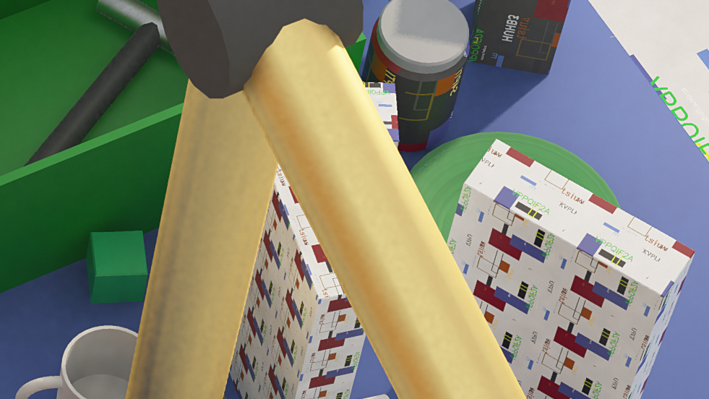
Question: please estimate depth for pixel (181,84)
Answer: 3.6 meters

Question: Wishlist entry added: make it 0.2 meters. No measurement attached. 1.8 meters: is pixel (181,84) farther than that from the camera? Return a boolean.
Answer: true

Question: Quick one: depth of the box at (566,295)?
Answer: 3.3 meters

